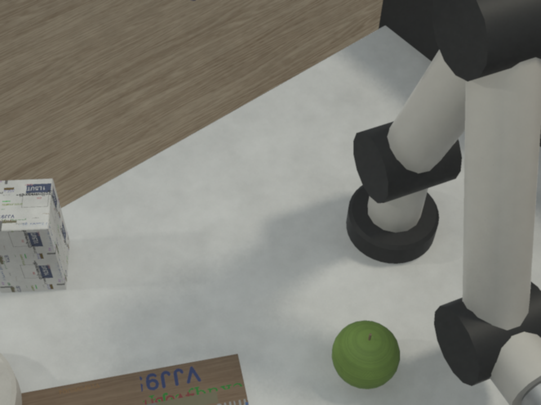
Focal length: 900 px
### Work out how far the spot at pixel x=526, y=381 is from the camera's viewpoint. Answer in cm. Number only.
78.8

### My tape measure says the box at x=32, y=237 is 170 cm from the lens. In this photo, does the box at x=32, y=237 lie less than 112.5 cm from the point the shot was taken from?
No.

